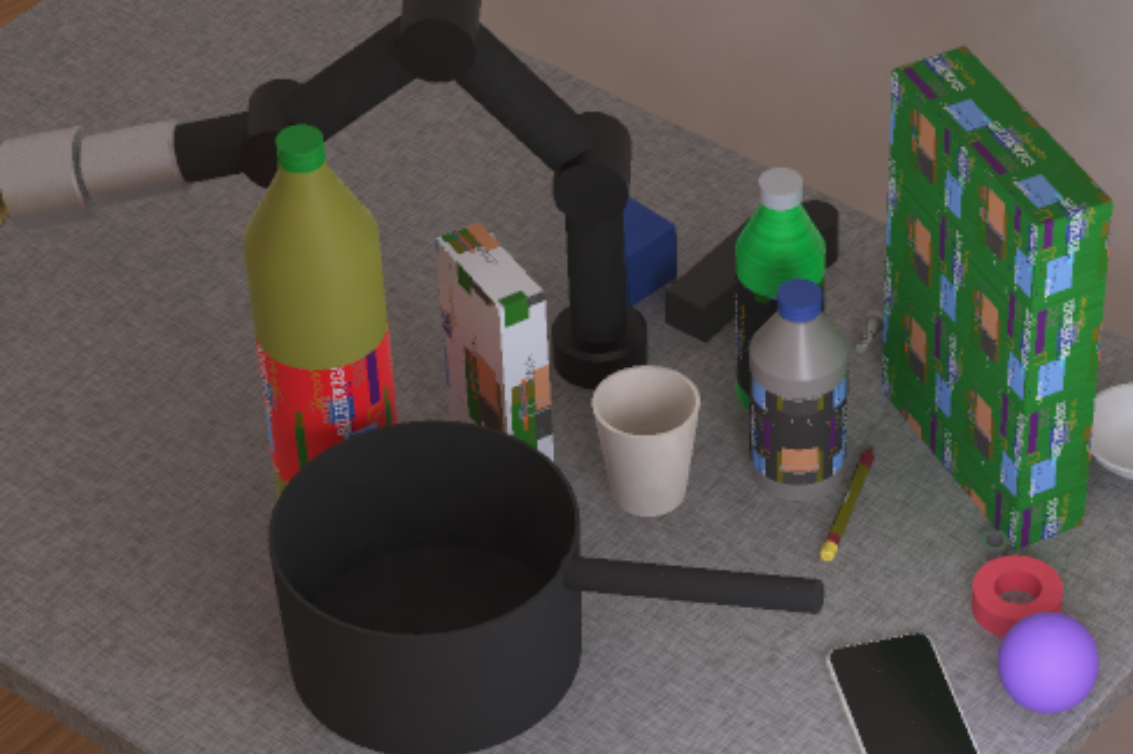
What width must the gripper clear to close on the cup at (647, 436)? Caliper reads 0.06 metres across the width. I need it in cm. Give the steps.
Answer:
Real size = 6.0 cm (as stated)
There's nothing to calculate: the width is 6.0 cm.
